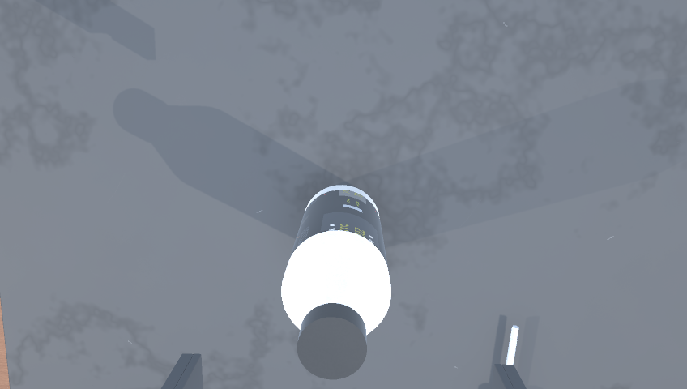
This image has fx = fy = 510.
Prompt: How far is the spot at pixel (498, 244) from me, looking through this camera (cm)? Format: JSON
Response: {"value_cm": 39.3}

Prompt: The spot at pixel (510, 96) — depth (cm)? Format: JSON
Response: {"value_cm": 36.5}

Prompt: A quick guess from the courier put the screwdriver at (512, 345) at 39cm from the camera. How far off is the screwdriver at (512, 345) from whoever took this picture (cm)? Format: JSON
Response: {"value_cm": 40}

